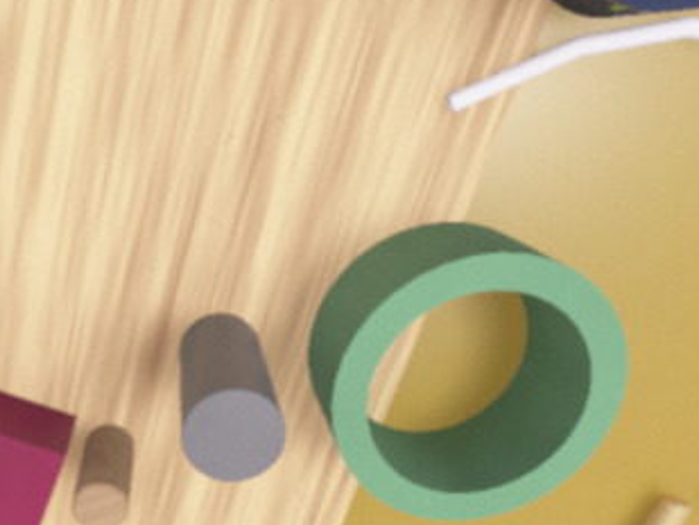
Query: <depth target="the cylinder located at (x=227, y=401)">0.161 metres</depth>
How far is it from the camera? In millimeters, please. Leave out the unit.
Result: 161
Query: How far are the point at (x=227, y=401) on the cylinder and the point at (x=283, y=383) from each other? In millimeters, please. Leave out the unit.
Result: 64
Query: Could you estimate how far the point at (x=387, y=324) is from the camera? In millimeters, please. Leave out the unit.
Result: 186
